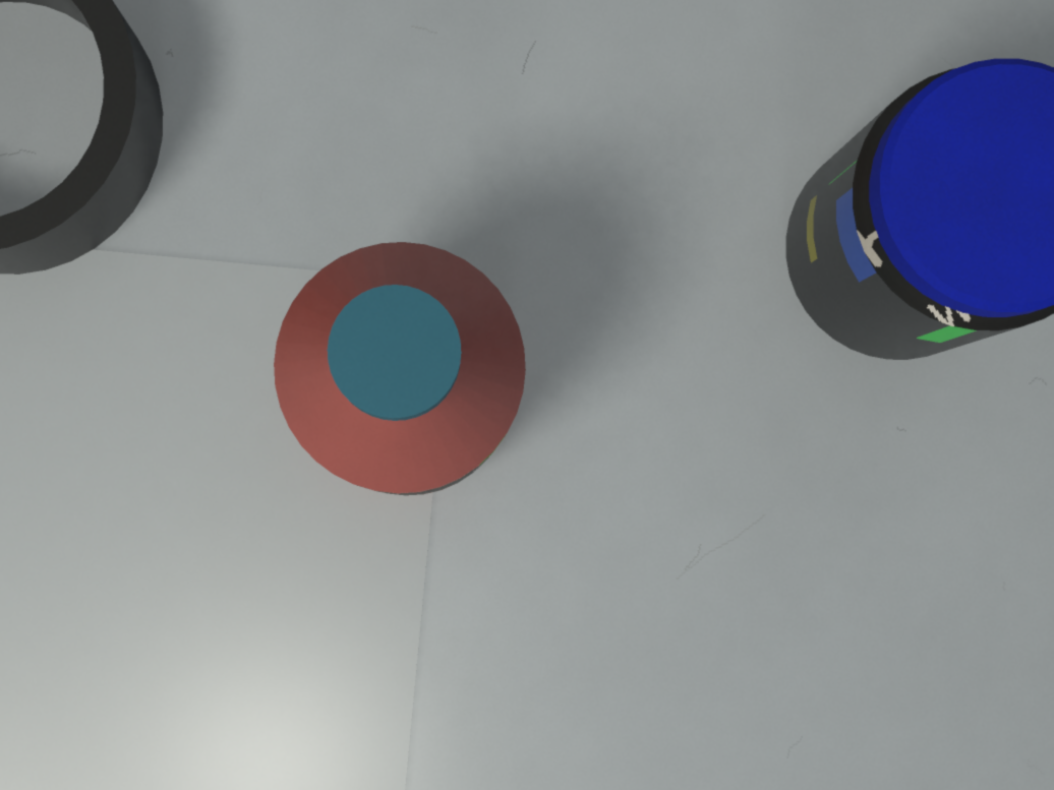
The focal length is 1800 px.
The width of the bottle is 6.2 centimeters.
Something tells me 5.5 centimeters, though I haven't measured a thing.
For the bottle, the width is 6.2 centimeters.
